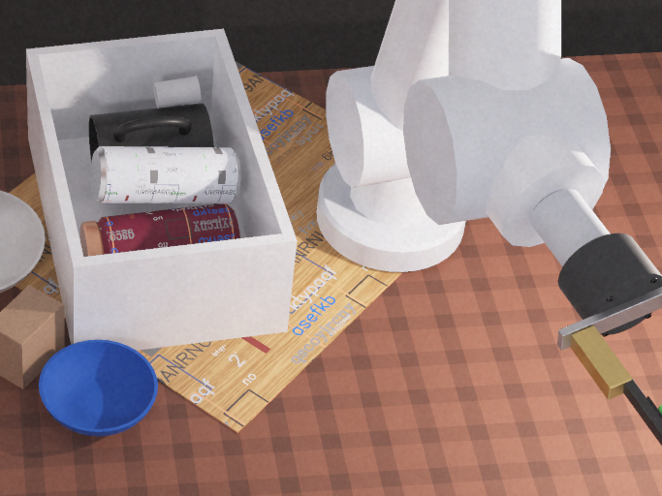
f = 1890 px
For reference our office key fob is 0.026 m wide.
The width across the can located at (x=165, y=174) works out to 0.05 m.
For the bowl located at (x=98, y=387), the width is 0.1 m.
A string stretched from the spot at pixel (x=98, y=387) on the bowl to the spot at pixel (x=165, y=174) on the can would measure 0.21 m.
